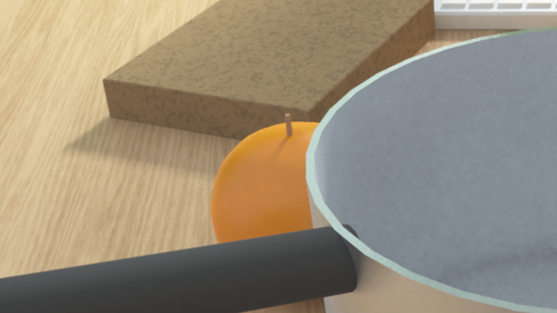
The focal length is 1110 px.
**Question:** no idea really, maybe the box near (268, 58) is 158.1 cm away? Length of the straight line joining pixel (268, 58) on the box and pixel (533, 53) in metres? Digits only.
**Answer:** 0.25

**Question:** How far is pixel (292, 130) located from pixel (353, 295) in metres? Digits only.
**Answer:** 0.156

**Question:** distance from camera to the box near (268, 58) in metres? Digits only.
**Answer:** 0.689

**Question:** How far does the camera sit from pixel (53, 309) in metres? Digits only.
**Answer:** 0.306

